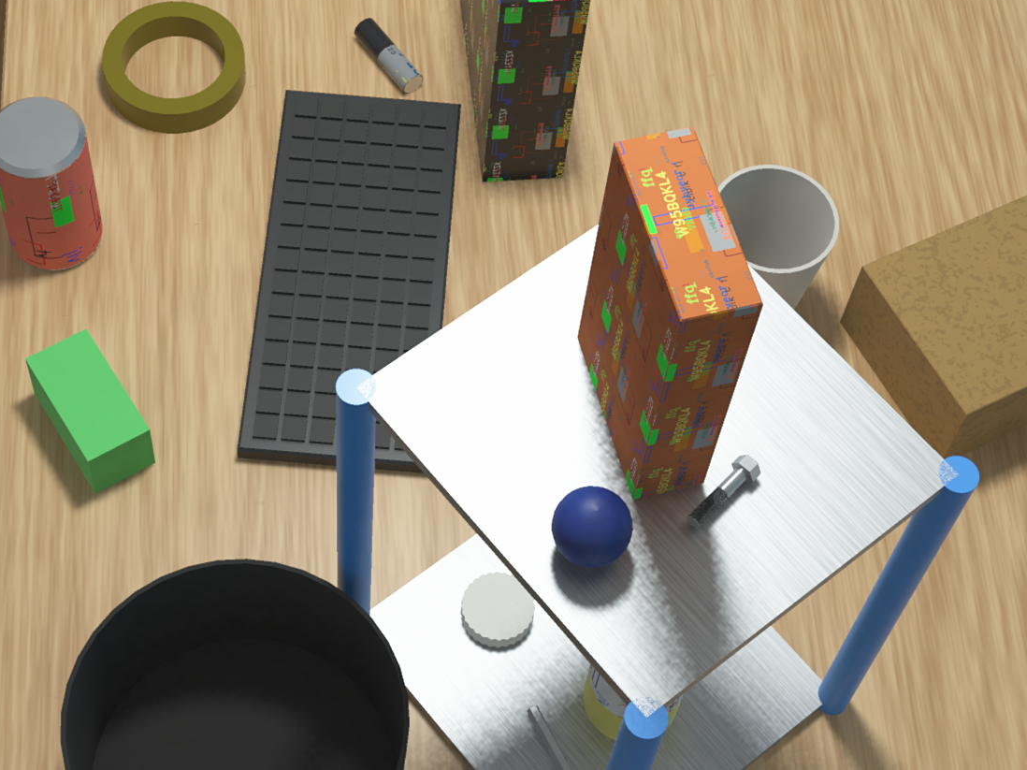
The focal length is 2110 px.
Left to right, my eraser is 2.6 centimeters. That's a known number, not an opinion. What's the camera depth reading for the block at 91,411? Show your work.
Real size: about 5.2 cm
Endpoints: (57, 430), (124, 390)
Size in pixels = sqrt((124 - 57)^2 + (430 - 390)^2) = 78 px
Distance = focal length * real size / size in pixels = 2110 * 5.2 / 78 = 140.7 cm
